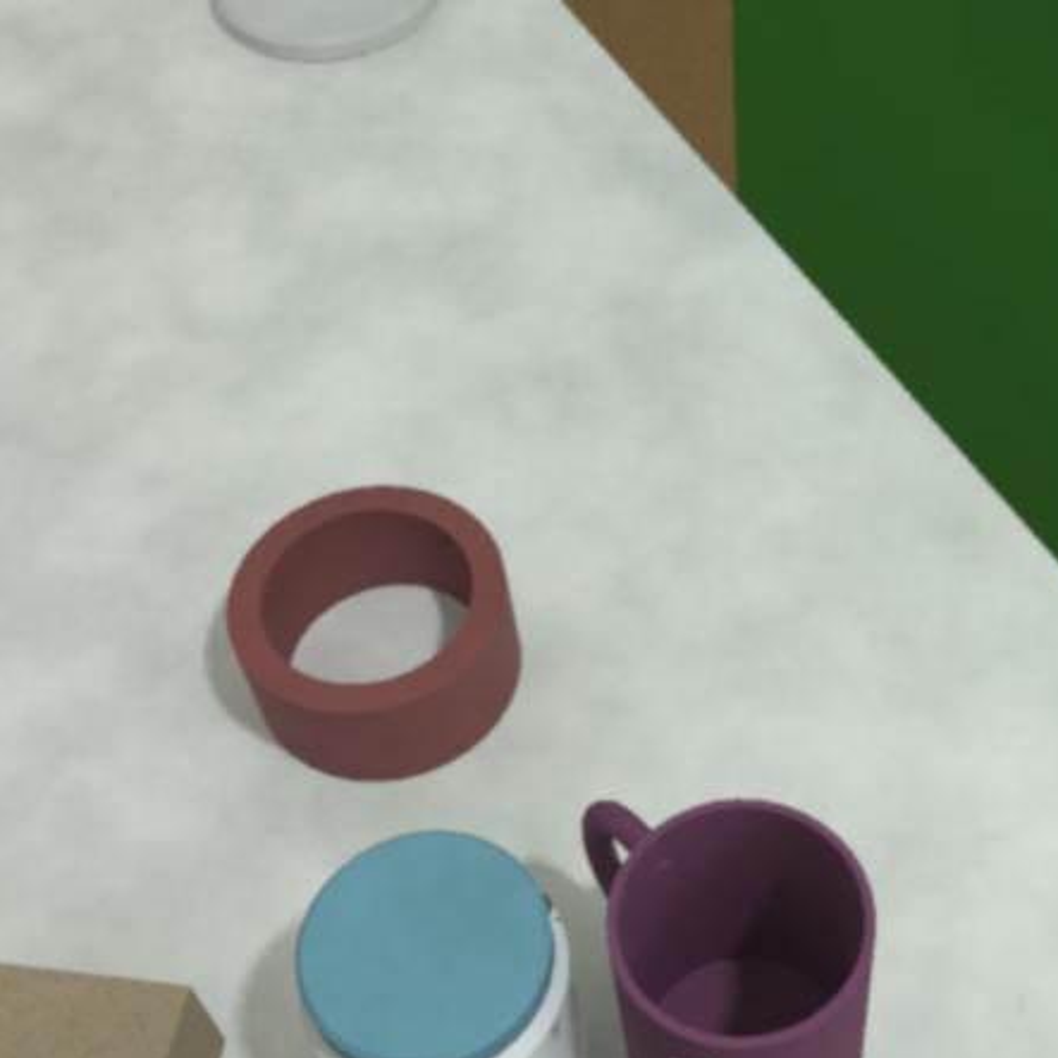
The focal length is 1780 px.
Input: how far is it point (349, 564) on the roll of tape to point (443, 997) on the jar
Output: 23.2 cm
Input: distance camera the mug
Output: 59.9 cm
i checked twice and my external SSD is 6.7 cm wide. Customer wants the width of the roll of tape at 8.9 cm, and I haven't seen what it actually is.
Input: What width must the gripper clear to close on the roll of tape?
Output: 9.6 cm
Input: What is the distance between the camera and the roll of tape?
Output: 68 cm
